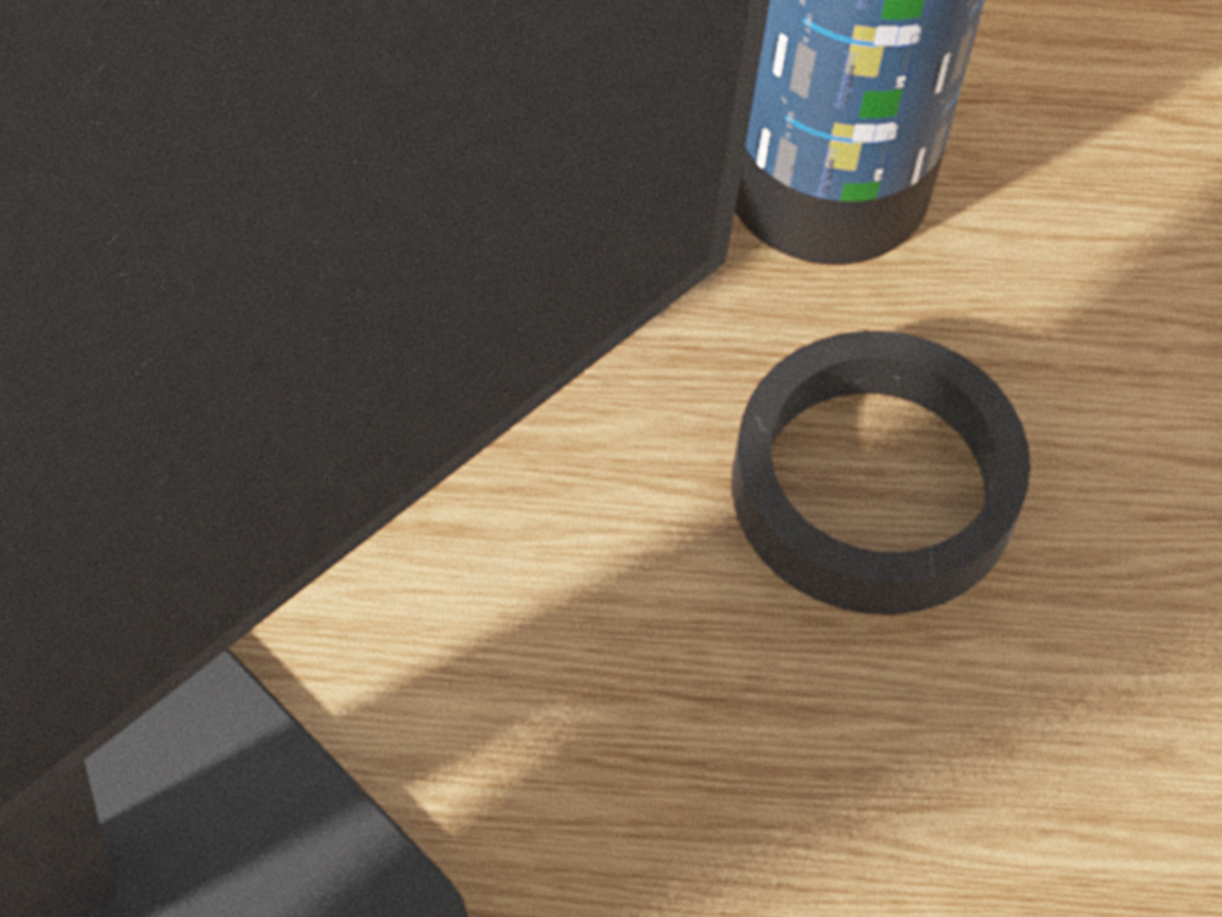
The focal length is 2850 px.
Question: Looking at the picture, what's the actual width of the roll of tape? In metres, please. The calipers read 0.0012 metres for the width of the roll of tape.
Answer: I think there's been a mix-up: it looks like 0.097 metres, not 0.0012 metres.

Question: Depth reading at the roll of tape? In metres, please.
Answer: It's roughly 0.987 metres from the lens.

